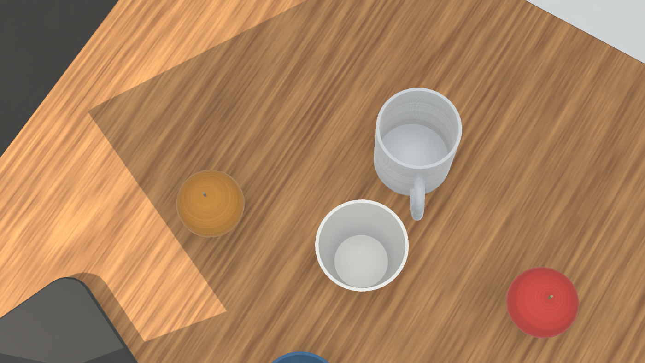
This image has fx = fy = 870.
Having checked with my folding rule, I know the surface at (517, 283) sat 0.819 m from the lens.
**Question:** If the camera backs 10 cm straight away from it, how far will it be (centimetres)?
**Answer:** That would be 91.9 cm.

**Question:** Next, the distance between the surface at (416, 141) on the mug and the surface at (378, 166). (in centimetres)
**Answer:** I get 6 cm.

